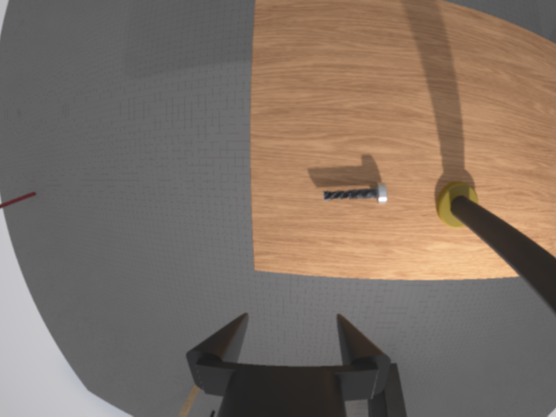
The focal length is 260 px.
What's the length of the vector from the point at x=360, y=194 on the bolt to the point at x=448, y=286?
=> about 1422 mm
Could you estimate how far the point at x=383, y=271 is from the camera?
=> about 493 mm
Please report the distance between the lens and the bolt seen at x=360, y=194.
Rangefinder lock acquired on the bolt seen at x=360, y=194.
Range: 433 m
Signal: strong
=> Roughly 433 mm. The 433 m figure must have the wrong number or unit.
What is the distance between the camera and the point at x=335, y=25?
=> about 375 mm
